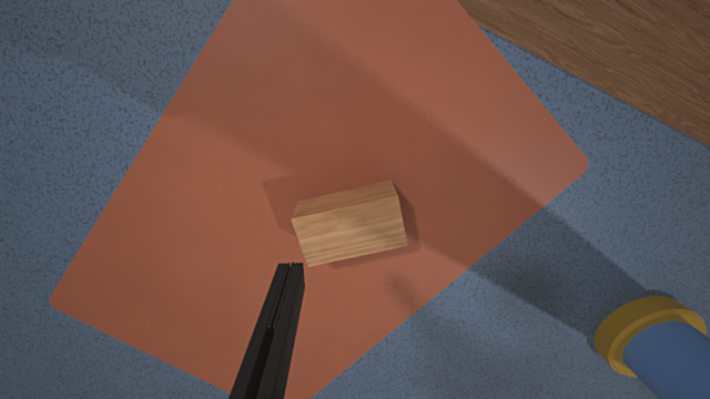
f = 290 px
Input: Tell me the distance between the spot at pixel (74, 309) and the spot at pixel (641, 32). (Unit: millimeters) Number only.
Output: 1266
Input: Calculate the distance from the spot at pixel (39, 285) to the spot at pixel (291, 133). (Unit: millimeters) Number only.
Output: 268
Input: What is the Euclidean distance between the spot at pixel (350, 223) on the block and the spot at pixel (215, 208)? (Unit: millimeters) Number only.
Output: 112
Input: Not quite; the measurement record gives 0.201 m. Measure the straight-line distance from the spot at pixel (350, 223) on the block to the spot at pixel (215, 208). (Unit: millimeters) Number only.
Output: 201
